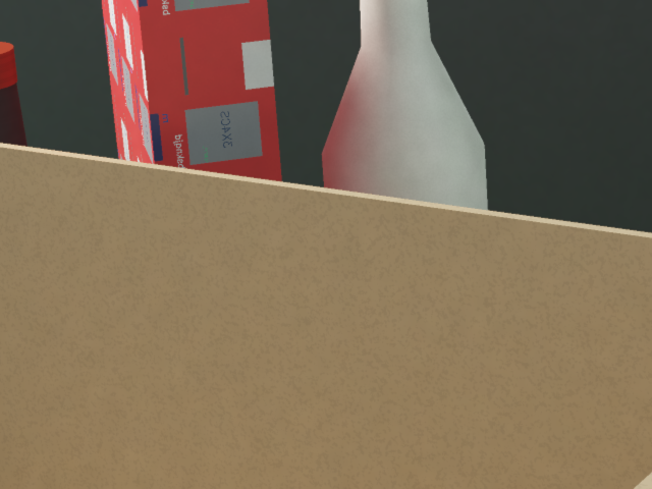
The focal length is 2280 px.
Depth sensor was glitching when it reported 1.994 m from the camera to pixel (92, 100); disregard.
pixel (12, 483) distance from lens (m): 1.058
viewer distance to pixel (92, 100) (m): 1.589
